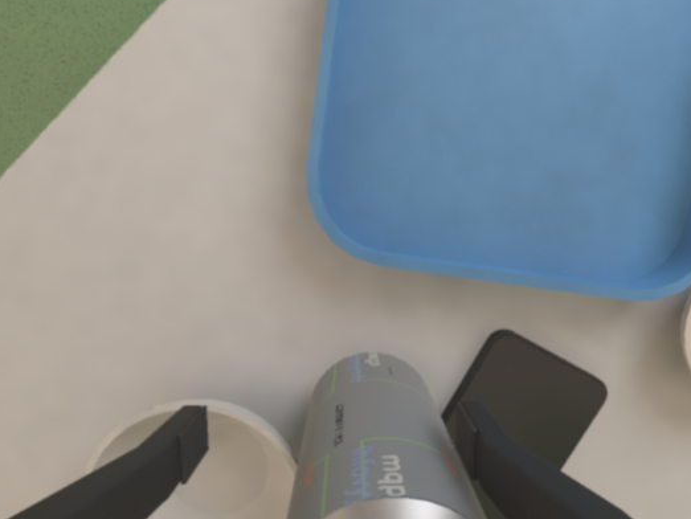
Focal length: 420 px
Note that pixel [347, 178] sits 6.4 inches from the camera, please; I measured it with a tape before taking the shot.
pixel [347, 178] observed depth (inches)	6.4
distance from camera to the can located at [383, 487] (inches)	3.4
